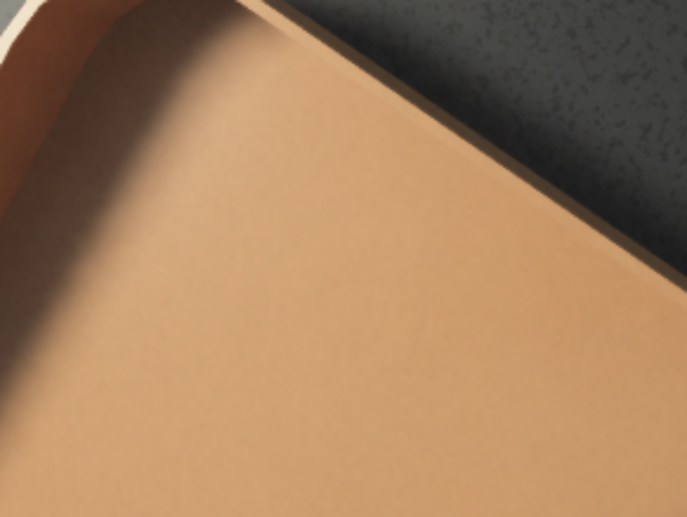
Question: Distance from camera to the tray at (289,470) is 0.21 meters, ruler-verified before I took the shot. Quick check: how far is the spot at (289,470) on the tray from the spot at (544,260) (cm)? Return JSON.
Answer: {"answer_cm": 7.5}

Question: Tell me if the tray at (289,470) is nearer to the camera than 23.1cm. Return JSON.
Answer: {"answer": true}

